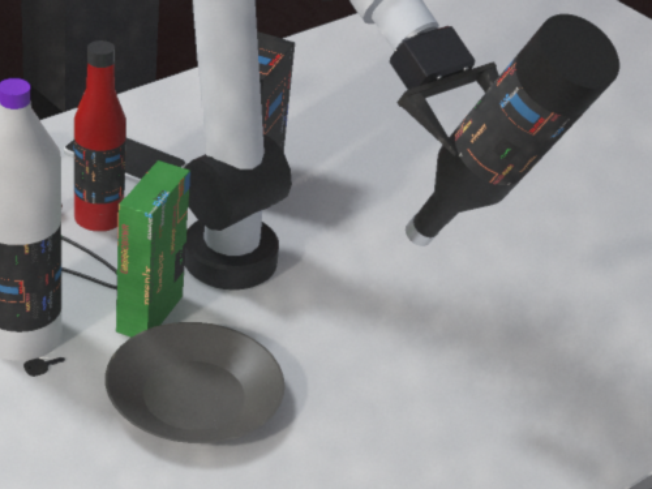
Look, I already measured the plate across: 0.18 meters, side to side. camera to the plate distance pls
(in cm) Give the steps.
True span ≈ 18.0 cm, as given
Edge pixels: (106, 382), (283, 382)
Span in the image = 283 - 106 = 177 px
Focal length ≈ 1520 px
Distance = focal length × true span / span in the image = 1520 × 18.0 / 177 = 154.6 cm
